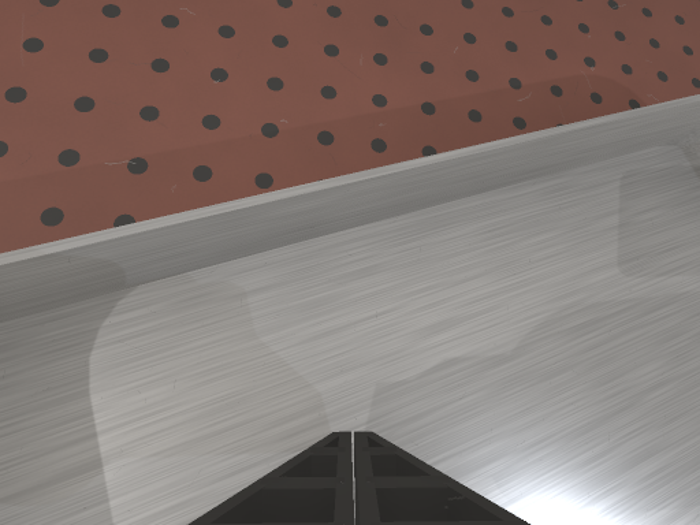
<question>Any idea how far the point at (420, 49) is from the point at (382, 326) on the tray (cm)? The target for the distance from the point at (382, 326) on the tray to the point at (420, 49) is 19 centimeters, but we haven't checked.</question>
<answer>roughly 12 centimeters</answer>
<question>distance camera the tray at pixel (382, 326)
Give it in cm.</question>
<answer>roughly 11 centimeters</answer>
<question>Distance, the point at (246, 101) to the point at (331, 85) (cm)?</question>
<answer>roughly 3 centimeters</answer>
